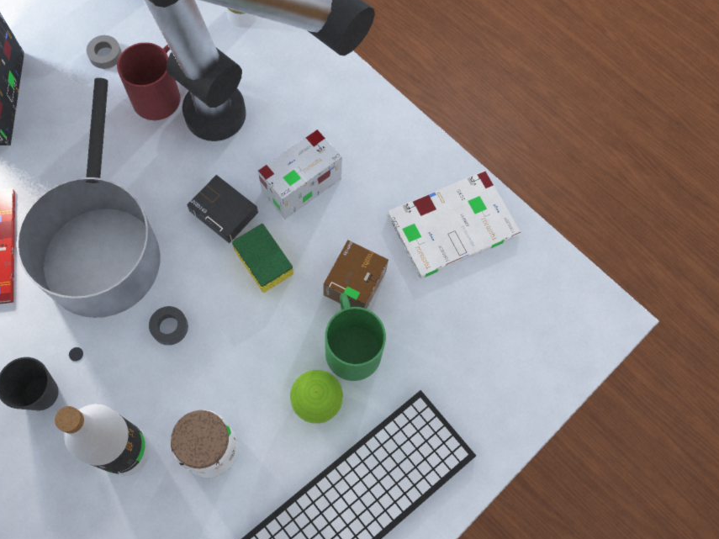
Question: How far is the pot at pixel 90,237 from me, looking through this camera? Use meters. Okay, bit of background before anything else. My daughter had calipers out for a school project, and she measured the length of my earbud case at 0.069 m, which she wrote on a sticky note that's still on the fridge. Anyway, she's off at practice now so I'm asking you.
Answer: 1.37 metres

